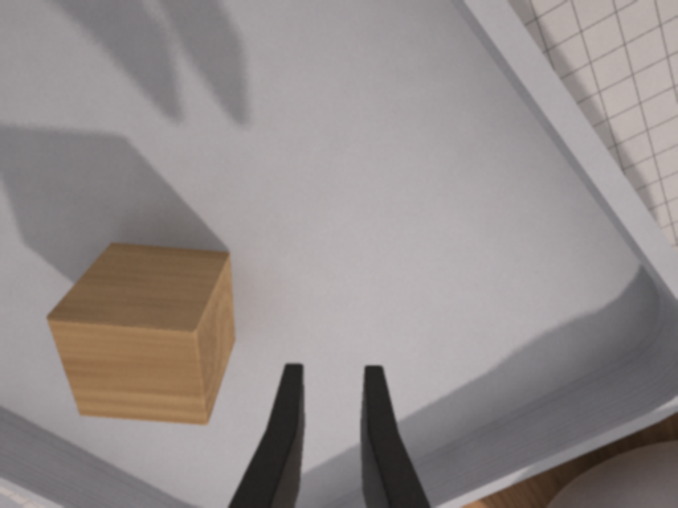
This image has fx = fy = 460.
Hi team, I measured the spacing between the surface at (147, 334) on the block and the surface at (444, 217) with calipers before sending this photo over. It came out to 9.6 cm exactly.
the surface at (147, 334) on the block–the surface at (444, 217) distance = 9.6 cm
